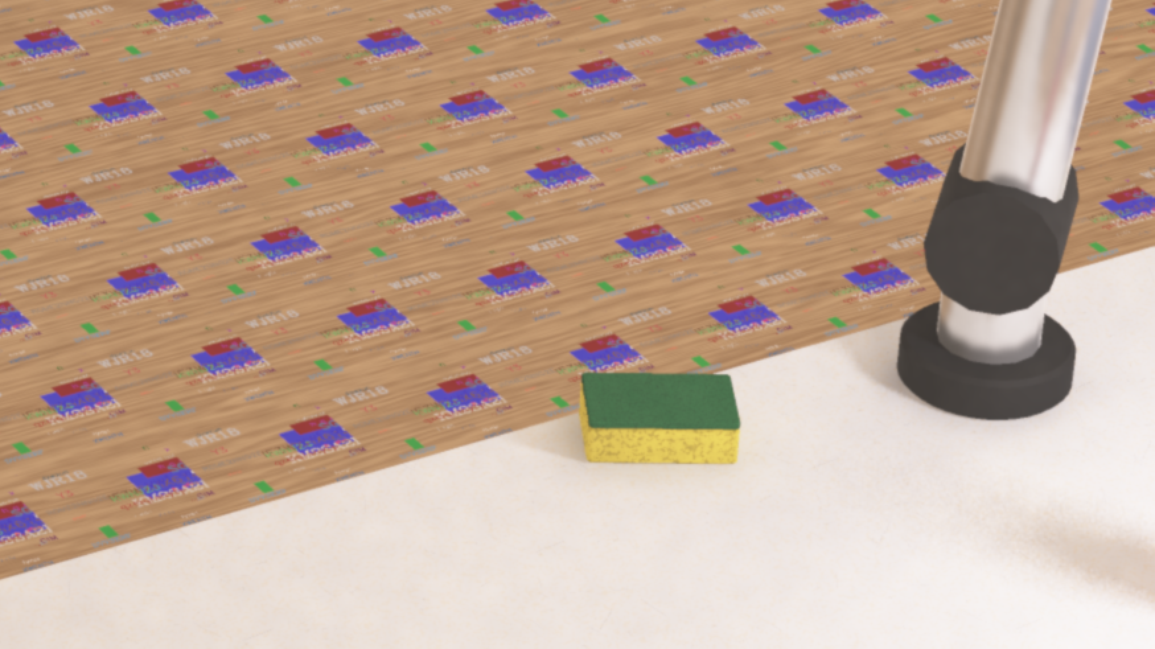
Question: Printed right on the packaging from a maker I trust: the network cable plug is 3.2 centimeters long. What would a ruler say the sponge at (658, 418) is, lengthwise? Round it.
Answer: 12 centimeters

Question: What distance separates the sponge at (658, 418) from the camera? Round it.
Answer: 398 centimeters

